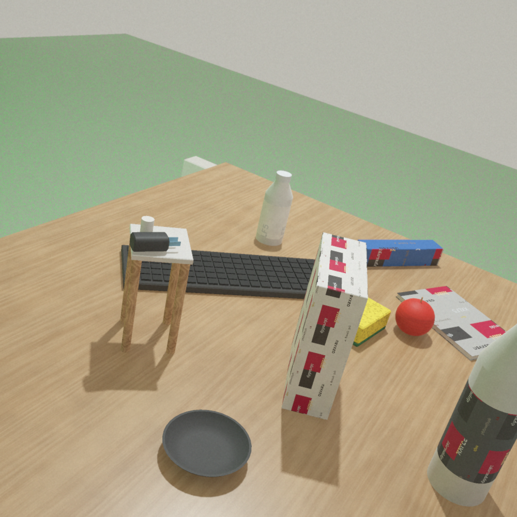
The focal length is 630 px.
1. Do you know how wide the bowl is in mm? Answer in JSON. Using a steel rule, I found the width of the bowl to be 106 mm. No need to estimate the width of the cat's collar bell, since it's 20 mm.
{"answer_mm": 106}
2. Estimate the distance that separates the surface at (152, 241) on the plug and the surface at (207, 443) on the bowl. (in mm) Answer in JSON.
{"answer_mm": 264}
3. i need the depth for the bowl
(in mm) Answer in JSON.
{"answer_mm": 773}
